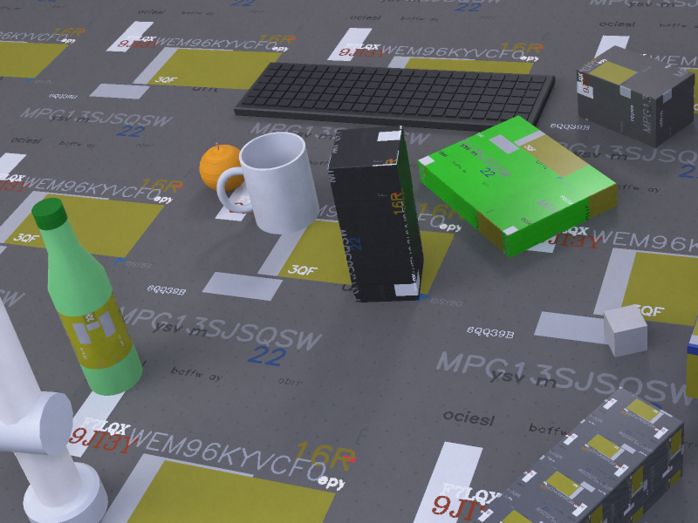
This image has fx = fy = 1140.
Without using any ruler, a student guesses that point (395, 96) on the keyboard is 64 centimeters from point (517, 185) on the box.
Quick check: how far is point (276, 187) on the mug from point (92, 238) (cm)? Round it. As the crow flies, point (276, 187) on the mug to point (92, 238) is 27 centimeters.
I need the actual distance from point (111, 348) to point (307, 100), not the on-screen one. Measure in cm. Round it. A straight line from point (111, 348) to point (307, 100) would be 56 centimeters long.
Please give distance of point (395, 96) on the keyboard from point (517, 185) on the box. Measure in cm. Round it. A straight line from point (395, 96) on the keyboard to point (517, 185) on the box would be 30 centimeters long.
